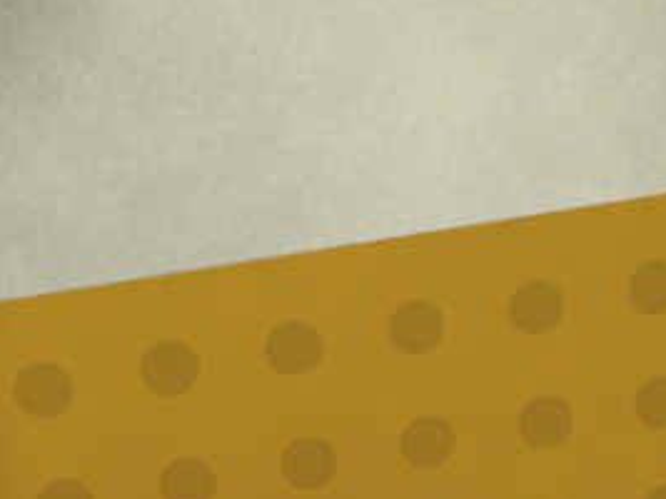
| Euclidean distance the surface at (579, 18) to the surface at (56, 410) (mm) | 78 |
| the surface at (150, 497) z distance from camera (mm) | 151 |
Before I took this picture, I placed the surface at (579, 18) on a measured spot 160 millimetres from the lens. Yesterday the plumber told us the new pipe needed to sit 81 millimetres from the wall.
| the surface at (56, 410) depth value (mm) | 160 |
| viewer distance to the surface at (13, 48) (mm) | 148 |
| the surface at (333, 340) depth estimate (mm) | 164 |
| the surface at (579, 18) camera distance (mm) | 160 |
